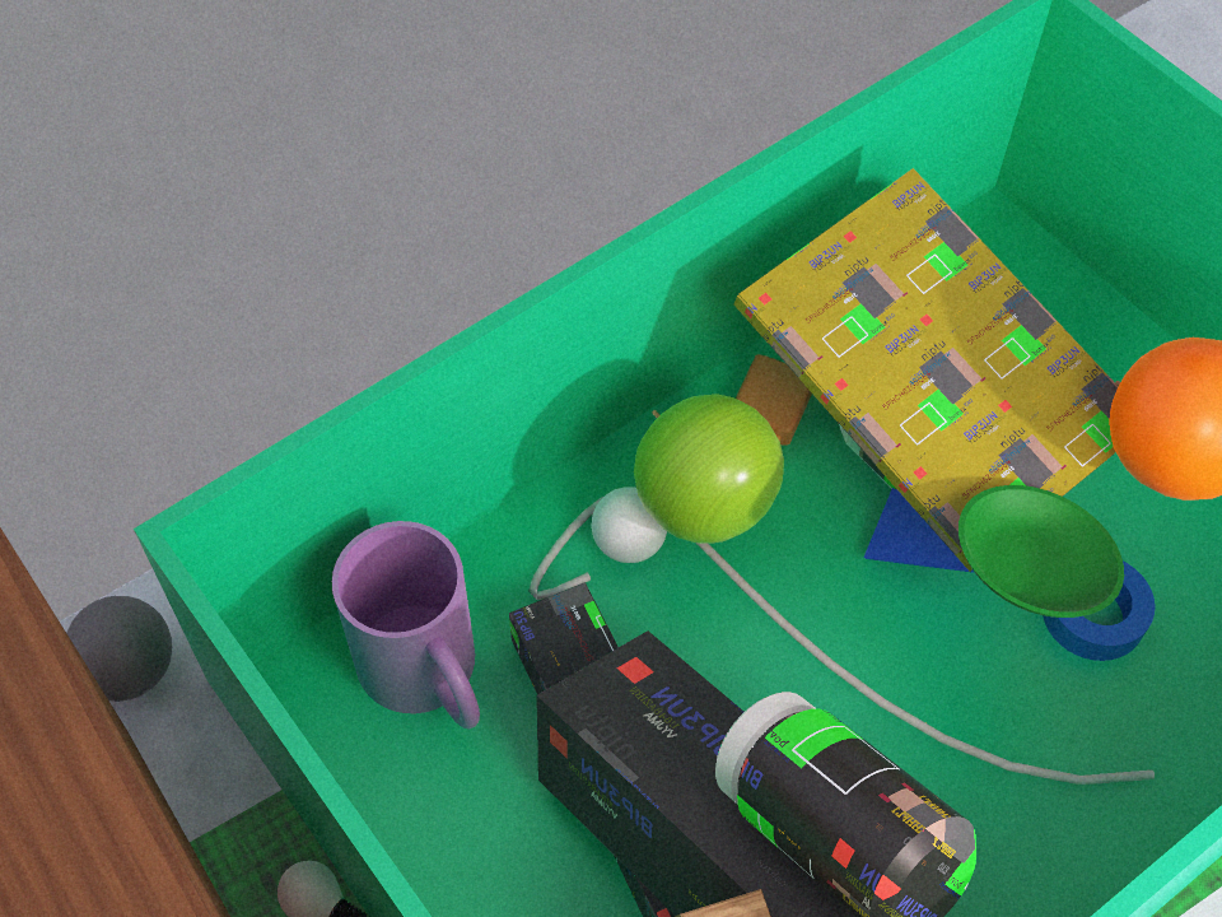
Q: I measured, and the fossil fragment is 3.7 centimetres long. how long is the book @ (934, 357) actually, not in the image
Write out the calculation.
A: Distance ≈ 86.1 cm
Opposite edges: (826, 232), (1057, 494)
Span in pixels = √((1057 - 826)² + (494 - 232)²) = 349 px
Focal length ≈ 1650 px
True span = distance · span in pixels / focal length = 86.1 · 349 / 1650 = 18.2 cm
